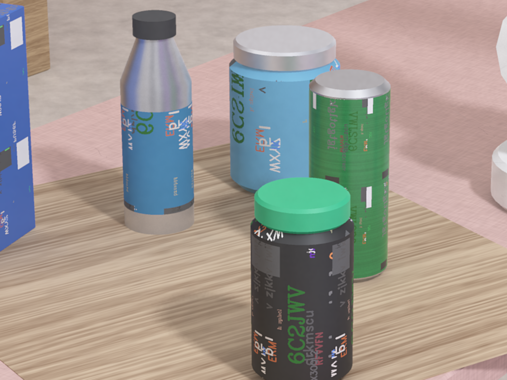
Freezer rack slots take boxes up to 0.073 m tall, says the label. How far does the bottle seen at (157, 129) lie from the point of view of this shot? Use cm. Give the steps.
Actual size: about 4.9 cm
Opposite edges: (121, 123), (192, 121)
Apparent size = sqrt((192 - 121)^2 + (123 - 121)^2) = 71 px
Focal length: about 1920 px
Depth = focal length * actual size / apparent size = 1920 * 4.9 / 71 = 132.5 cm
